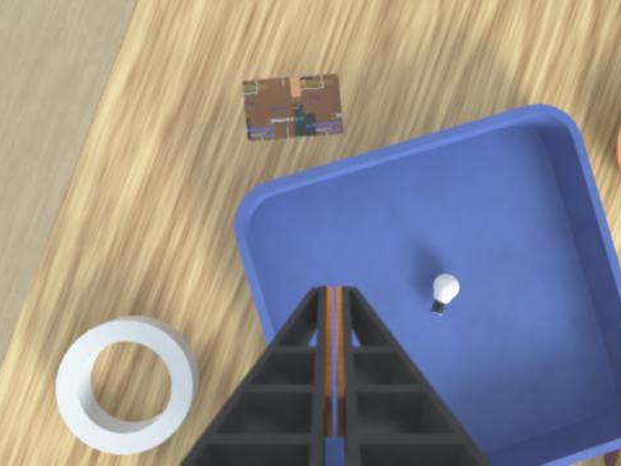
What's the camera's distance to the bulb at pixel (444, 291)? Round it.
approx. 40 cm

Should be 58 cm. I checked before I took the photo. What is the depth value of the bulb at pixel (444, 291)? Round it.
58 cm

